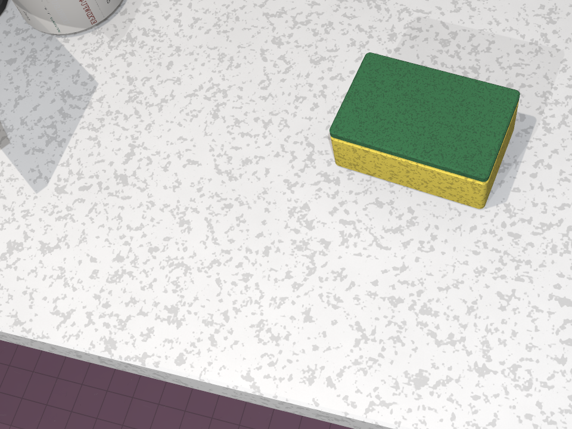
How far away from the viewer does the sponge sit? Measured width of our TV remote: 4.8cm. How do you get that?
Actual size ≈ 10.1 cm
Edge pixels: (343, 102), (505, 151)
Size in pixels = √((505 − 343)² + (151 − 102)²) = 169 px
Focal length ≈ 820 px
Distance from the camera = focal length × actual size / size in pixels = 820 × 10.1 / 169 = 49.0 cm
